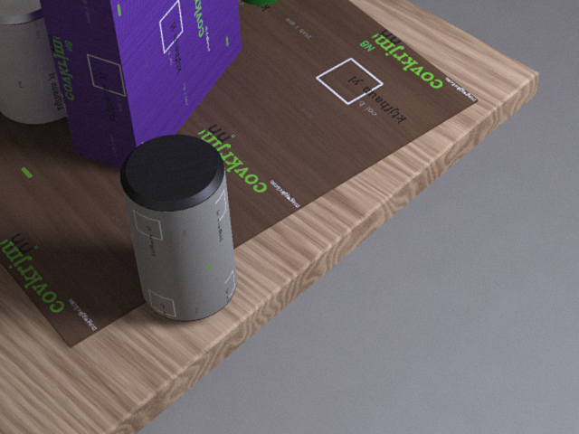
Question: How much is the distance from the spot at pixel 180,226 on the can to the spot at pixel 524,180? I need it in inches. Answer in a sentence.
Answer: They're about 44.3 in apart.

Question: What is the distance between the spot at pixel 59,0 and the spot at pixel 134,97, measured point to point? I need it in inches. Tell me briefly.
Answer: approx 3.6 in

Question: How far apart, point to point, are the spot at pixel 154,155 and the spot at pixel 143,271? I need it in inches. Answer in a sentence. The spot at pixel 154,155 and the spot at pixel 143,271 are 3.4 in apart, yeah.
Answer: The answer is 3.4 in.

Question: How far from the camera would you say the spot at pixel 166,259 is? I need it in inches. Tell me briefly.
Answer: 32.6 in.

